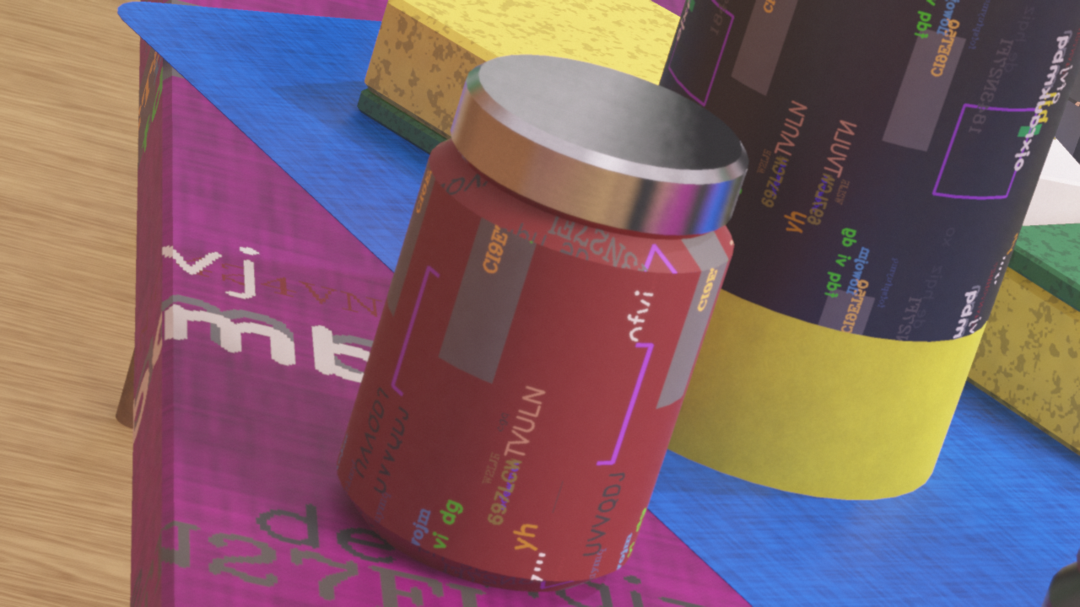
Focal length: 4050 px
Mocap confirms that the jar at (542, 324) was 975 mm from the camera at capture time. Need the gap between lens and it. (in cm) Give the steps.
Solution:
Distance from the camera = 97.5 cm (given)
Answer: 97.5 cm
